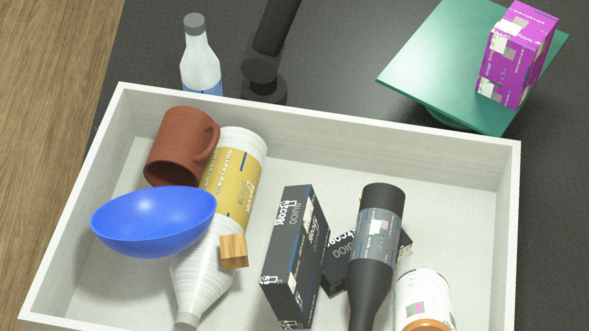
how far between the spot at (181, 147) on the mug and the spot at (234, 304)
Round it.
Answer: 23 centimeters
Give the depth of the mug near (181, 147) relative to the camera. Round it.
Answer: 116 centimeters
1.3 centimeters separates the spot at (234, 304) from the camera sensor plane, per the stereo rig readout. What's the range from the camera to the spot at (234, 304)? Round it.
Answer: 1.3 centimeters can't be right. It looks like about 116 centimeters.
